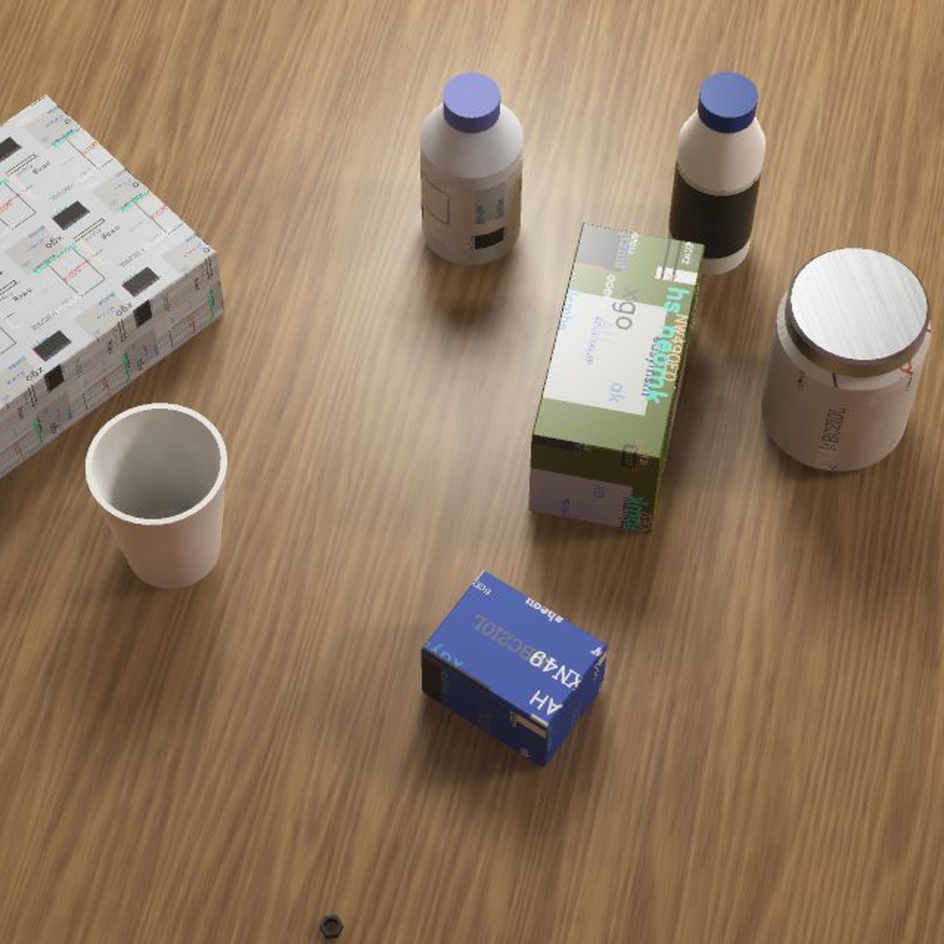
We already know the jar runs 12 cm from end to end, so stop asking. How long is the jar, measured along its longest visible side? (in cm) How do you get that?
Real size = 12.0 cm (your figure)
No estimate is needed, so the answer is 12.0 cm.
